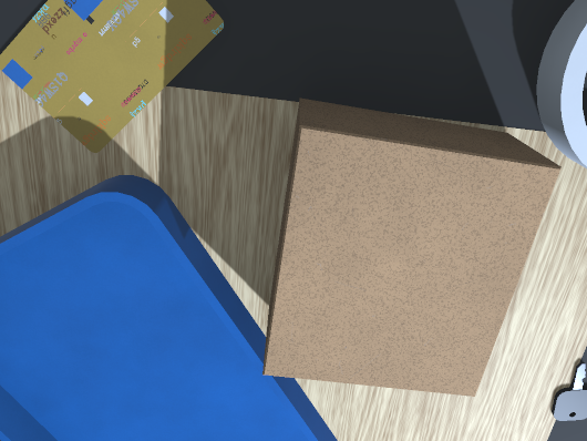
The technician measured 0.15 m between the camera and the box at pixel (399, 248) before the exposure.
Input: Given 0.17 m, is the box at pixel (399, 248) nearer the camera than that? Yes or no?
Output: yes
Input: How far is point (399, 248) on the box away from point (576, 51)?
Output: 0.08 m
